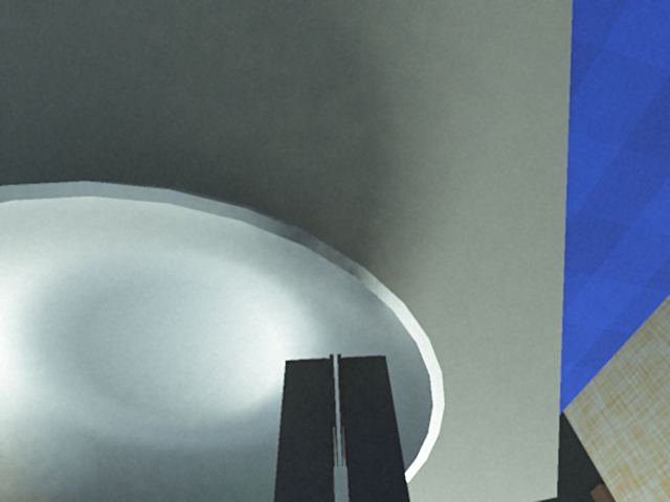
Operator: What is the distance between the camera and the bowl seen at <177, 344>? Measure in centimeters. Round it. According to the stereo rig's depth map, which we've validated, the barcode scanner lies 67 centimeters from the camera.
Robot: 14 centimeters.
